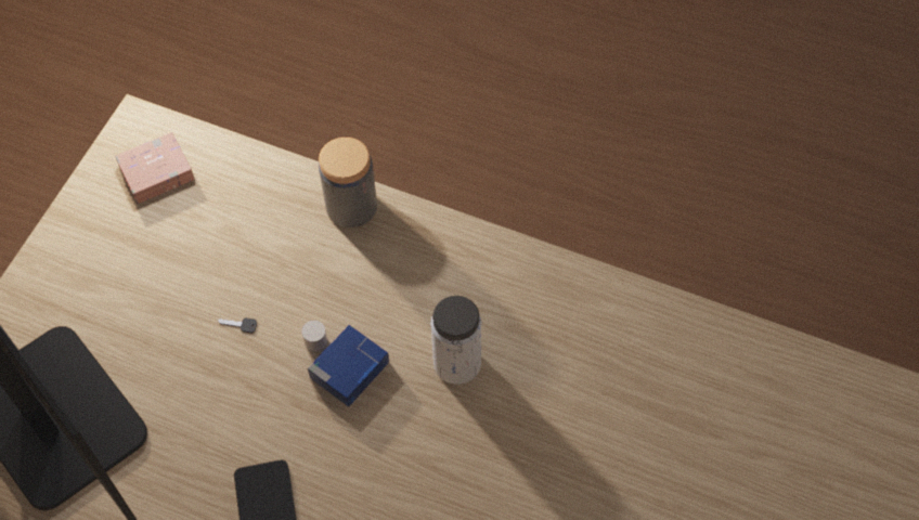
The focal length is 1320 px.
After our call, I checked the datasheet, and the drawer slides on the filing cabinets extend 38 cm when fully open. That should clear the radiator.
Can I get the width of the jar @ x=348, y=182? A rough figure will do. around 7 cm
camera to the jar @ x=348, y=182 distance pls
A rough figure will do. around 175 cm
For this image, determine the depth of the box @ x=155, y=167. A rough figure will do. around 188 cm
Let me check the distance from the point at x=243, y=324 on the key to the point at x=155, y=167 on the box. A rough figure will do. around 28 cm
